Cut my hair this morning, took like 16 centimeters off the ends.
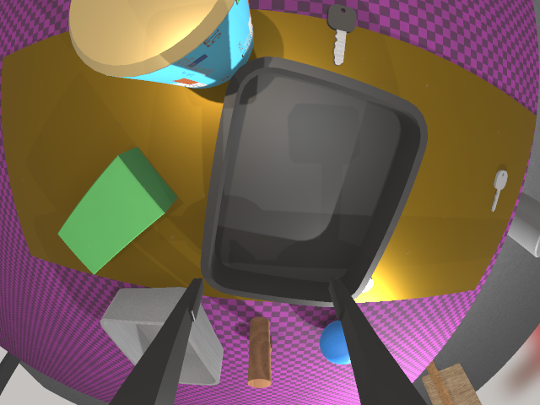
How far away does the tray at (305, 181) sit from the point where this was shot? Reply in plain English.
About 19.6 centimeters from the camera.
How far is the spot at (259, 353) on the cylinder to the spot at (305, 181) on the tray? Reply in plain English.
About 17.5 centimeters, straight-line.
